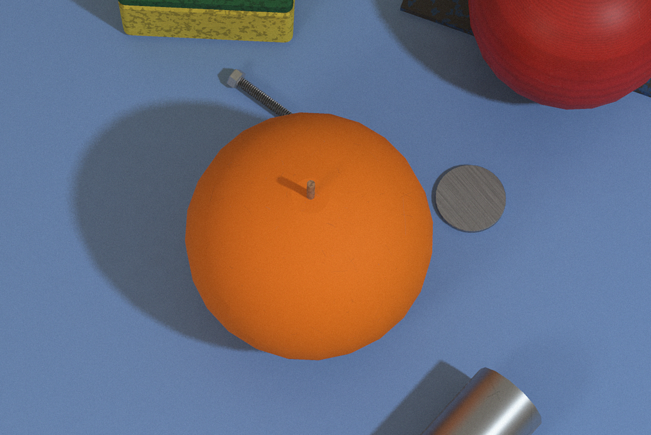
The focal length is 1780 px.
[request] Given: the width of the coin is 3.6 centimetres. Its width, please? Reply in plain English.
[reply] 3.6 centimetres wide.
